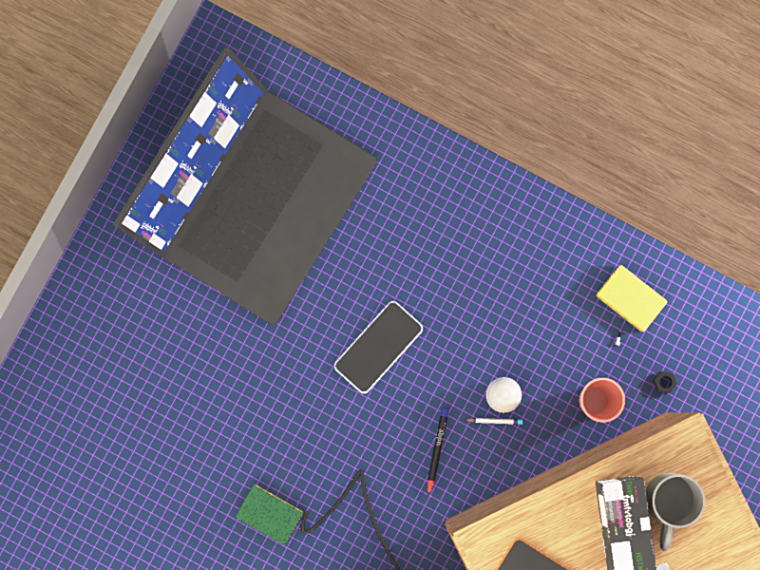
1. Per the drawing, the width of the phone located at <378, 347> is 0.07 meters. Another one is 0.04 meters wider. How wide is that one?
0.11 meters
